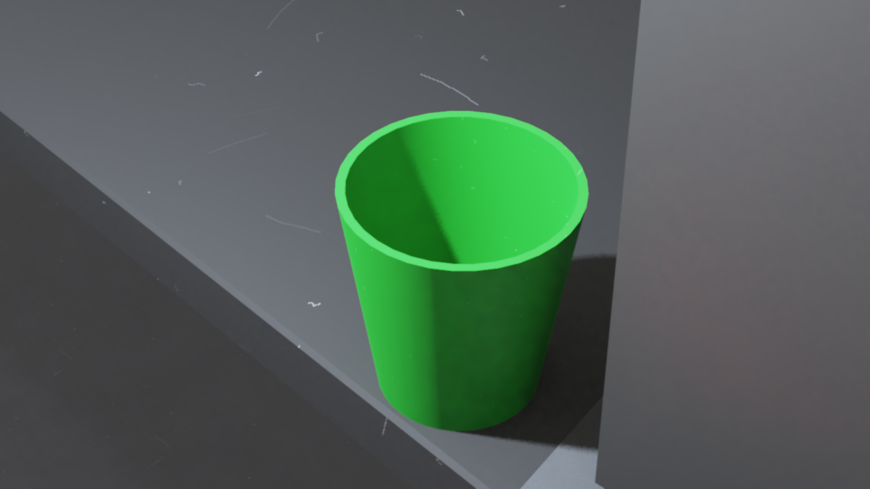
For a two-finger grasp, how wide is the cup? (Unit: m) 0.073 meters.
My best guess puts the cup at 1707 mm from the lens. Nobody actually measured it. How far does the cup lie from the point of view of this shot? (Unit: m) 0.608 meters.
